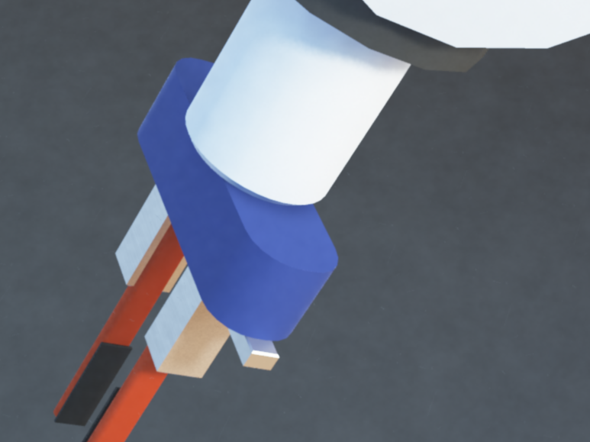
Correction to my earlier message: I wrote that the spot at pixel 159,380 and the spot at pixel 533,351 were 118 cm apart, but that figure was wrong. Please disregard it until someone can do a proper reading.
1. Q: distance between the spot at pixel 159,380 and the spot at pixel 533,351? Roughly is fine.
144 cm.
